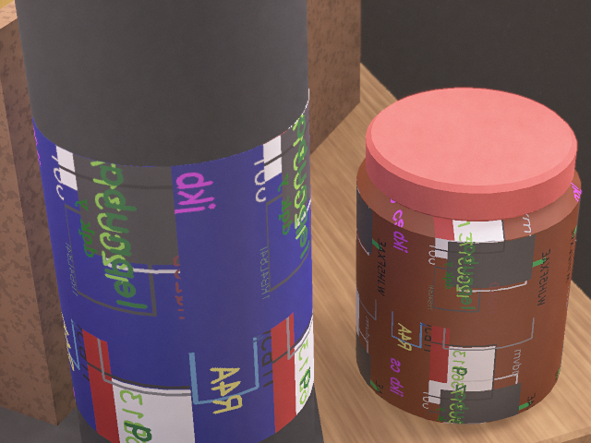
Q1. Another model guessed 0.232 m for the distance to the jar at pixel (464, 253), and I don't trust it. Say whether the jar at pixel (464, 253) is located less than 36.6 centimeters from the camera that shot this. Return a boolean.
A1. False

